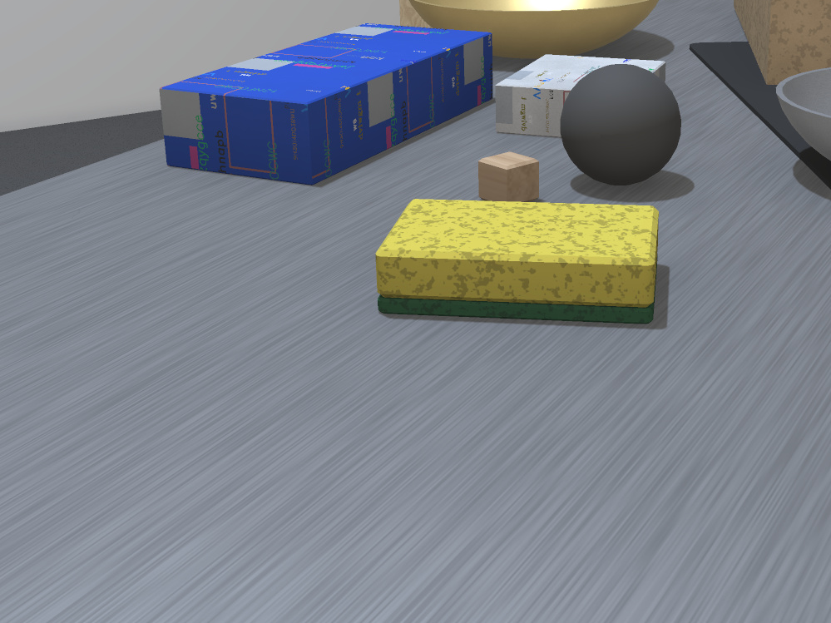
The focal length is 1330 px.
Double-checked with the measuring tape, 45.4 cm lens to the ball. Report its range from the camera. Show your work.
Depth = 45.4 cm (given)
There's nothing to calculate: the depth is 45.4 cm.
